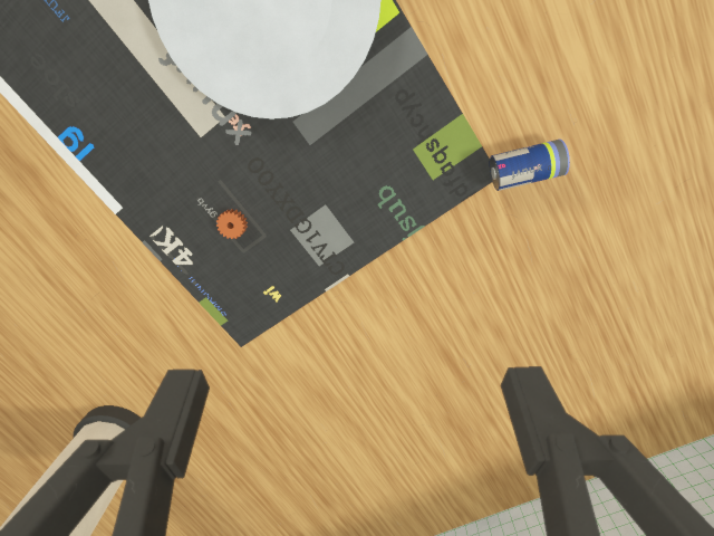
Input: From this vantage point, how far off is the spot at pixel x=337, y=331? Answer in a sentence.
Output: The camera is separated from the spot at pixel x=337, y=331 by 471 mm.
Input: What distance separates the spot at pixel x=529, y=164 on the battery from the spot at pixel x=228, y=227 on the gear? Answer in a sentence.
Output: As the crow flies, the spot at pixel x=529, y=164 on the battery to the spot at pixel x=228, y=227 on the gear is 290 mm.
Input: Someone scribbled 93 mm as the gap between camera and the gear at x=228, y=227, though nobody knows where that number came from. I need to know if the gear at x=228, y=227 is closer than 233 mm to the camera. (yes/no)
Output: No
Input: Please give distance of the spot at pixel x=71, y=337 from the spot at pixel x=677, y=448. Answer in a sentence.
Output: A string stretched from the spot at pixel x=71, y=337 to the spot at pixel x=677, y=448 would measure 751 mm.
